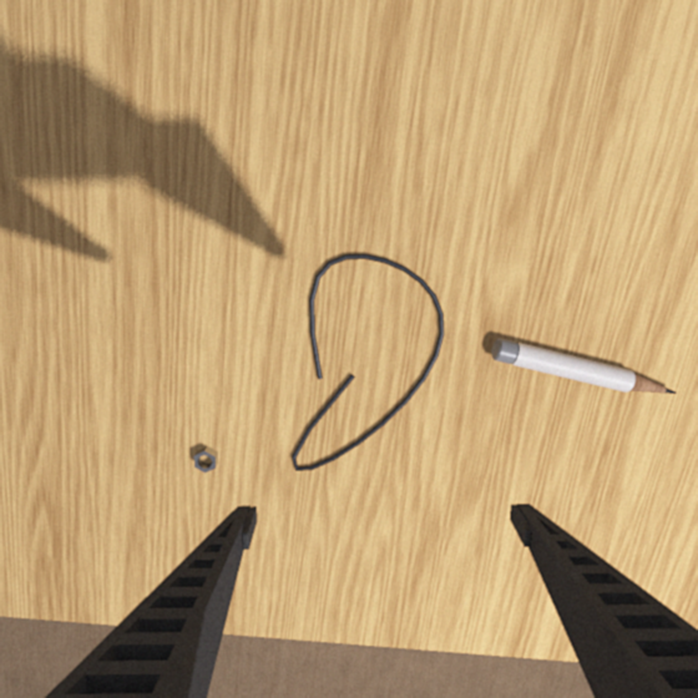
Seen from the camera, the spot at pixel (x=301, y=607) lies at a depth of 347 millimeters.
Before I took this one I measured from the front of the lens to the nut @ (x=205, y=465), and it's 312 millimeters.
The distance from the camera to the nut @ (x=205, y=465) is 312 millimeters.
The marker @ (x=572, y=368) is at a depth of 291 millimeters.
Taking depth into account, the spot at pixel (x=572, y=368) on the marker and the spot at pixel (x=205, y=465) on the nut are 223 millimeters apart.
